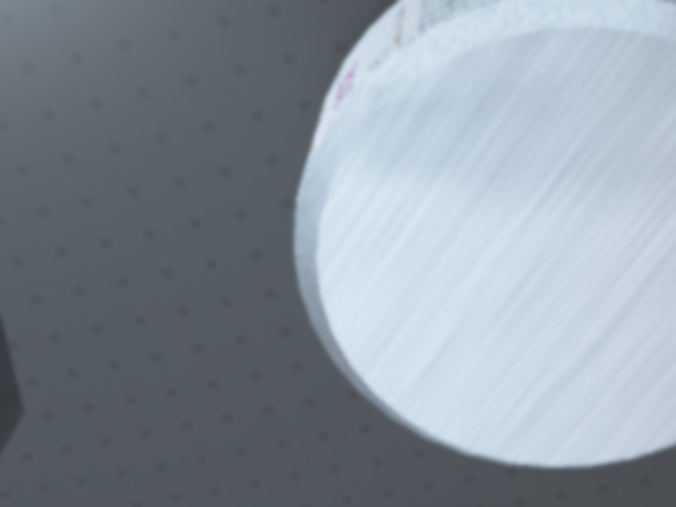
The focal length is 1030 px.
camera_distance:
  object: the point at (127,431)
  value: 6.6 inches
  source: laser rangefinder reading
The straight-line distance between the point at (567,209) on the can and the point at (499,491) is 2.8 inches.
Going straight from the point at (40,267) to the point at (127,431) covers 1.2 inches.
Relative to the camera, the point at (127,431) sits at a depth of 6.6 inches.
